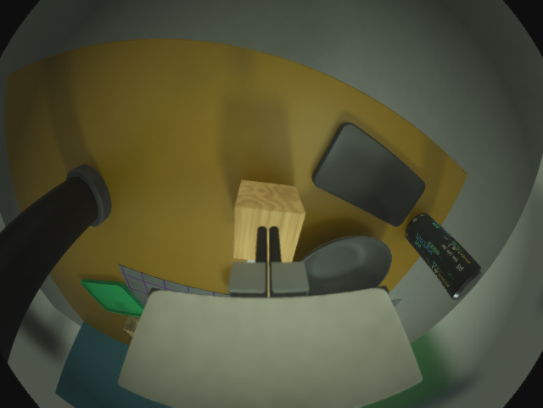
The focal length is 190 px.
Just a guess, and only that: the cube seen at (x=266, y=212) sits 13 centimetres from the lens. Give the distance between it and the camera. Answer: about 15 centimetres
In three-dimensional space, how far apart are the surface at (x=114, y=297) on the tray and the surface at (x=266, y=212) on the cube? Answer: about 44.8 centimetres
